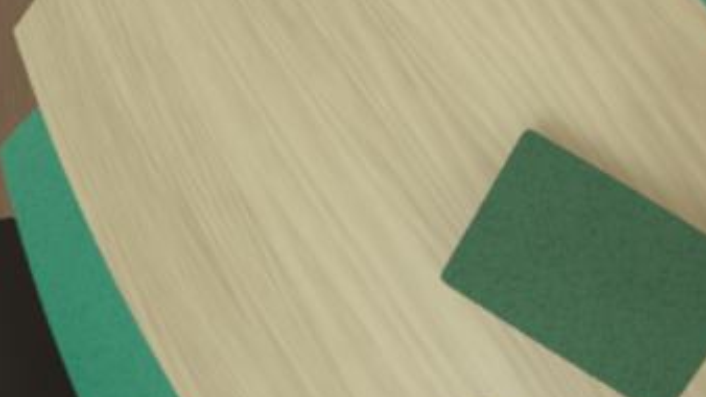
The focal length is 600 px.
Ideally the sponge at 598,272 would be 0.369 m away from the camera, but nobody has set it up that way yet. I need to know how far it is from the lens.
0.222 m
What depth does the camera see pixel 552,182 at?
0.23 m
